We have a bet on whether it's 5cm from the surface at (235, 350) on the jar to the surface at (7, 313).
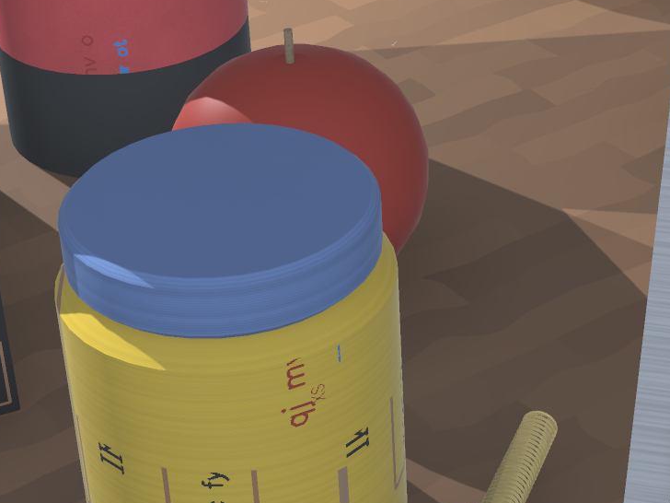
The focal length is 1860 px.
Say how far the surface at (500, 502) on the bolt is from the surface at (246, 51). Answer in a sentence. The vector from the surface at (500, 502) on the bolt to the surface at (246, 51) has a length of 24.3cm.
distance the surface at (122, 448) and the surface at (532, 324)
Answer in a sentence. The Euclidean distance from the surface at (122, 448) to the surface at (532, 324) measures 17.9cm.
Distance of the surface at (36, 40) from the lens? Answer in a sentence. The surface at (36, 40) is at a depth of 61.5cm.
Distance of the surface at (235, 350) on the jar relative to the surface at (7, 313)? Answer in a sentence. Between the surface at (235, 350) on the jar and the surface at (7, 313), the distance is 20cm.
